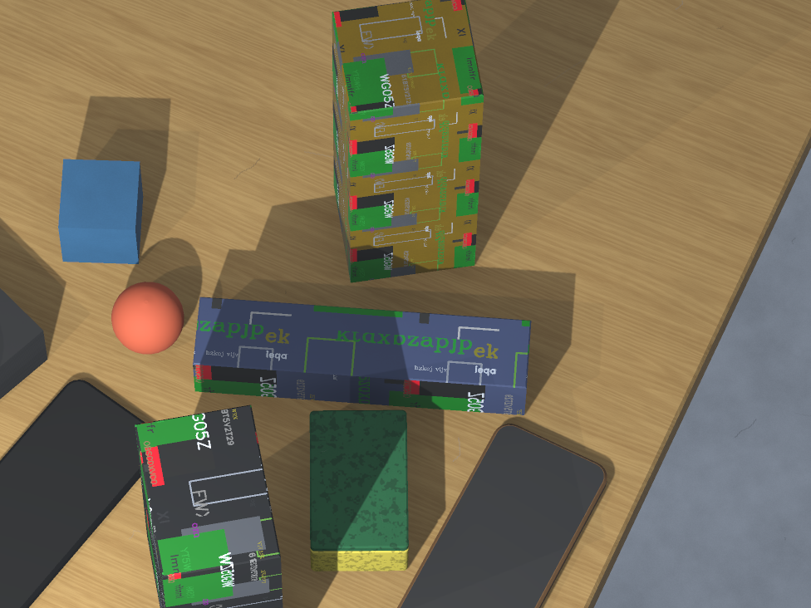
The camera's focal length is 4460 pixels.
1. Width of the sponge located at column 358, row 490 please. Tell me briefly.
My estimate is 0.06 m.
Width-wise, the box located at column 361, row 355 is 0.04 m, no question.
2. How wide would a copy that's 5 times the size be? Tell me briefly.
Going by the figure you gave, it's 0.2 m.
